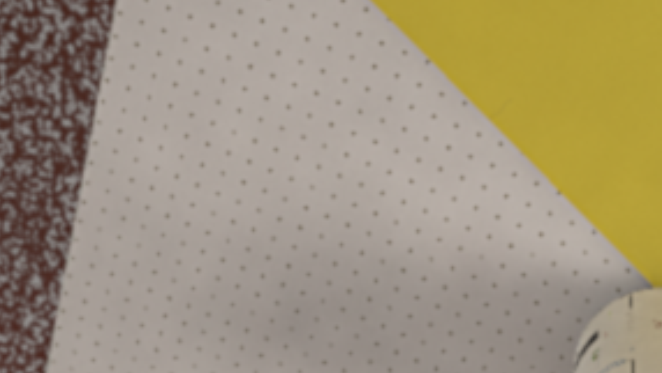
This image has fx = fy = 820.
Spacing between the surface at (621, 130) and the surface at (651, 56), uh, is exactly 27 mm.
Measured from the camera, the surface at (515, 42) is 280 mm away.
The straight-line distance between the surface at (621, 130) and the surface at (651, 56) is 27 mm.
